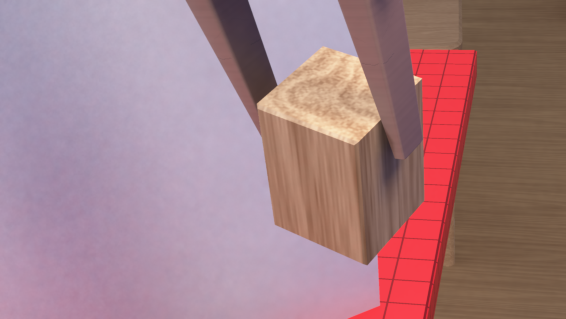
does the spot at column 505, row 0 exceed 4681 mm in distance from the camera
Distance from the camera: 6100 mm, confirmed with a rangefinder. yes
